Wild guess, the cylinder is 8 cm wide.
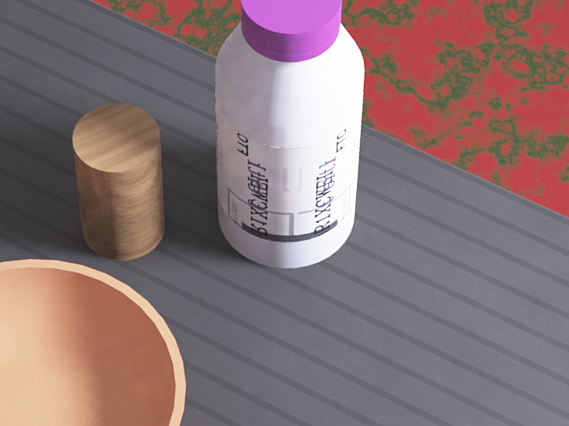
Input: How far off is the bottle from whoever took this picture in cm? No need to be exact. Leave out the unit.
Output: 64
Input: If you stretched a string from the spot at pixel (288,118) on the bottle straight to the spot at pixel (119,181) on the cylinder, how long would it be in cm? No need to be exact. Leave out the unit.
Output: 6
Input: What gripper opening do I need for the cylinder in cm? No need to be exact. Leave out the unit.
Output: 3
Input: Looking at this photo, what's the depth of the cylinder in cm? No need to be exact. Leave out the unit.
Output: 67
